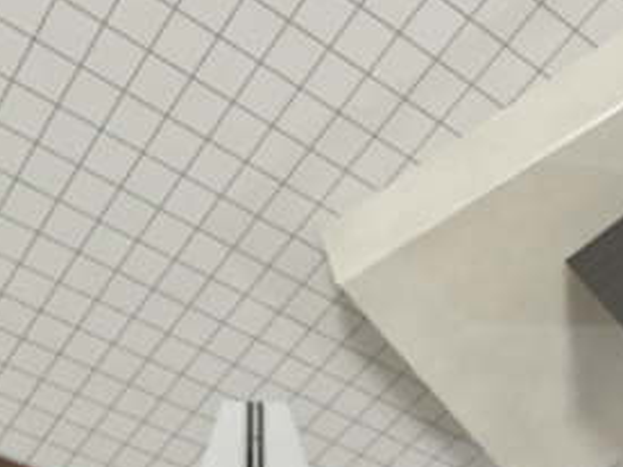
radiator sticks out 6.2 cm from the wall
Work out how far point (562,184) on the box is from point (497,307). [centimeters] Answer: About 5 cm
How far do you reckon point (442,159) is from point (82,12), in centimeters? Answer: About 13.5 cm
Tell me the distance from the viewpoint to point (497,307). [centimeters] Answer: About 23.5 cm
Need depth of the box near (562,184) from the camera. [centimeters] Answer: About 21.1 cm
